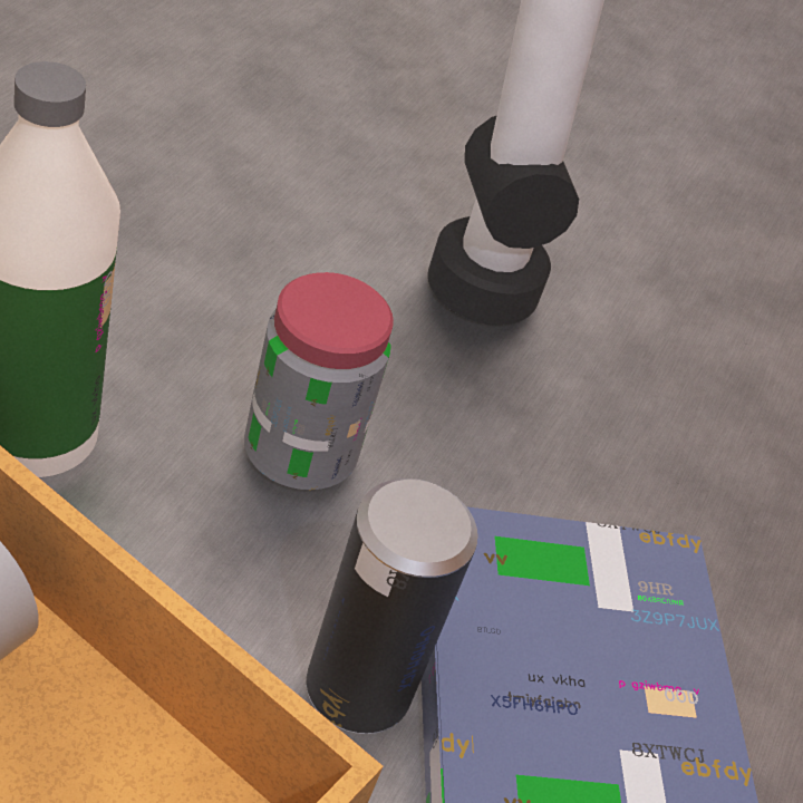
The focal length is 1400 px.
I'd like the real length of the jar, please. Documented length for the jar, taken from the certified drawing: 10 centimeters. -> 10 centimeters
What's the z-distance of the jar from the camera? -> about 59 centimeters
